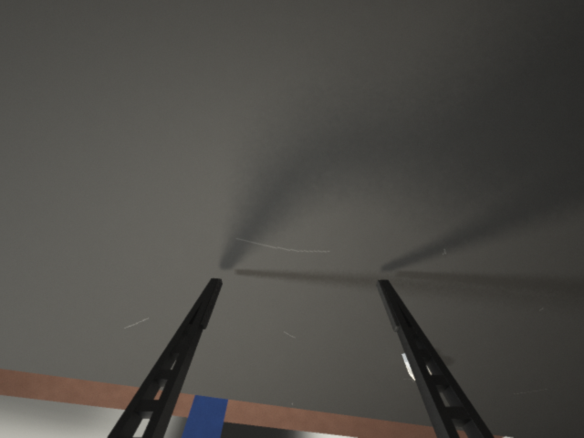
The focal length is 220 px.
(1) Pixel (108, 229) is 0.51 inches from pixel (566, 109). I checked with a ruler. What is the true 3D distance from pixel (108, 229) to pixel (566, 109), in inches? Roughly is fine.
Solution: 0.51 inches can't be right. It looks like about 8 inches.
